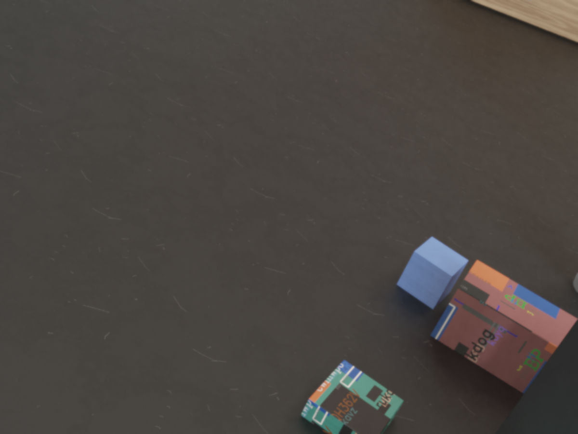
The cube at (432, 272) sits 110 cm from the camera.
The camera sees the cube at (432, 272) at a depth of 110 cm.
